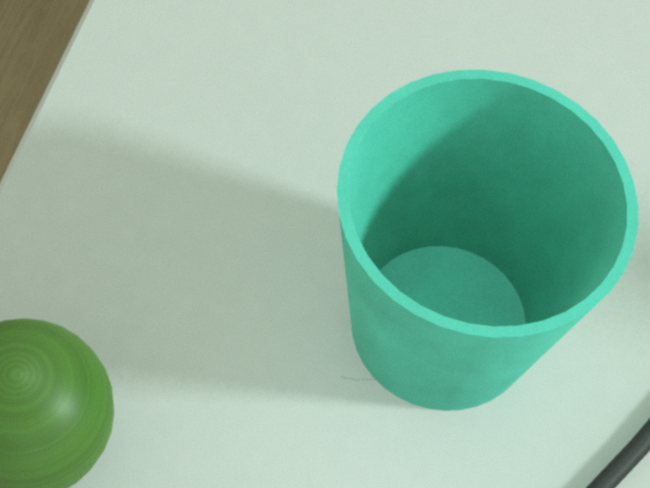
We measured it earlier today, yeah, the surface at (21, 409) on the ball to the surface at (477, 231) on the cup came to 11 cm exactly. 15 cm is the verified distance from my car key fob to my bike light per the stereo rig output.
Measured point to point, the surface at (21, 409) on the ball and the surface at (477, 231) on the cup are 11 cm apart.
